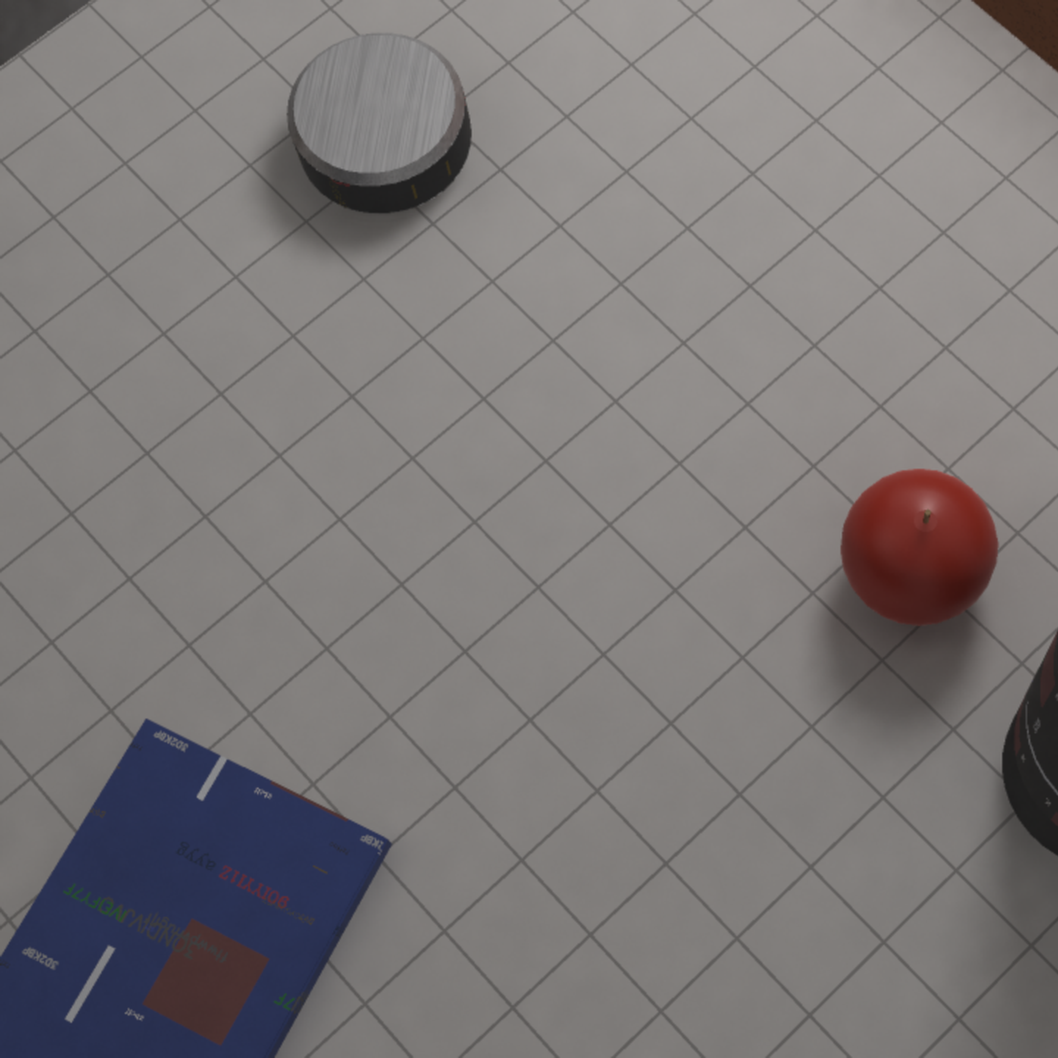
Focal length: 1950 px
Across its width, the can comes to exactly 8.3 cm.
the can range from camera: 92.8 cm
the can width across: 8.3 cm
